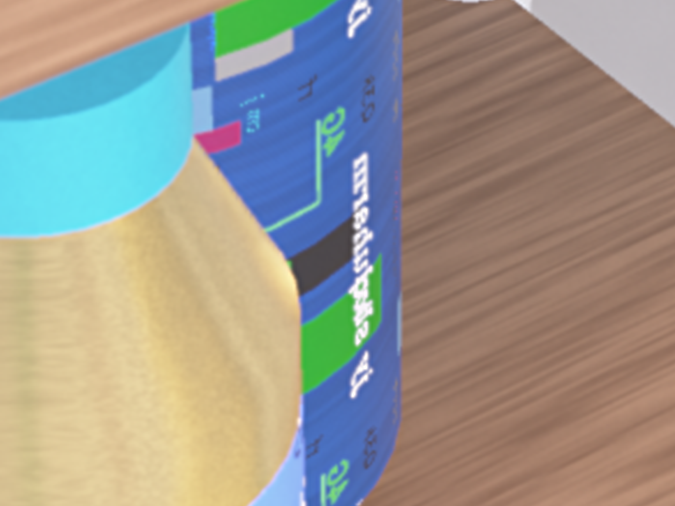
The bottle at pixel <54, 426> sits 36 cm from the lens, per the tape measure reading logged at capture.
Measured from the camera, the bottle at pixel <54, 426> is 36 cm away.
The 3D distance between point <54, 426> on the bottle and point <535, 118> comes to 18 cm.
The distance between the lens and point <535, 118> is 53 cm.
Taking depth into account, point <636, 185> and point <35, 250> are 18 cm apart.
